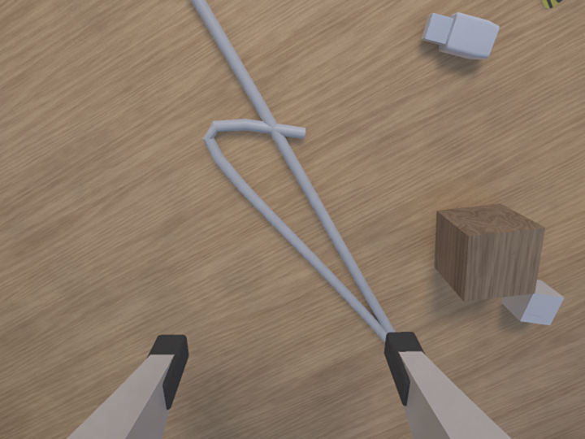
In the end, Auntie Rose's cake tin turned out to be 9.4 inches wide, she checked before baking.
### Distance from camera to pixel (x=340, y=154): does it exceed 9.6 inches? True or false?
false

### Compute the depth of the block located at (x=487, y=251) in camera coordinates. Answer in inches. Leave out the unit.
7.1

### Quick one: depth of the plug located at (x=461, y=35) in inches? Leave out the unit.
6.6

